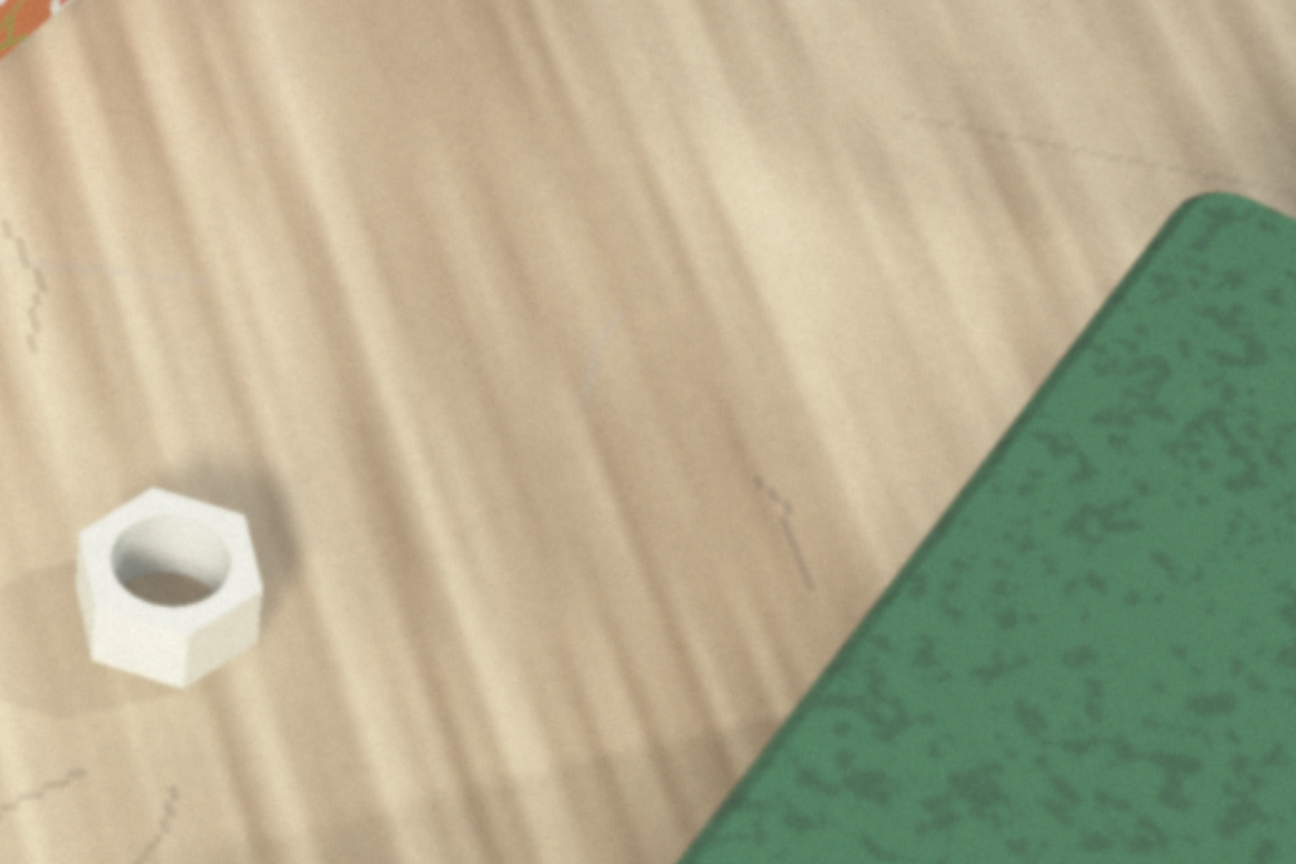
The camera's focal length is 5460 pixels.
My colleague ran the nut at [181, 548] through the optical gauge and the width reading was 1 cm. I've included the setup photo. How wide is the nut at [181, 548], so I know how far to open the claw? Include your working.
Actual span ≈ 1.0 cm (as stated)
So the width is 1.0 cm.
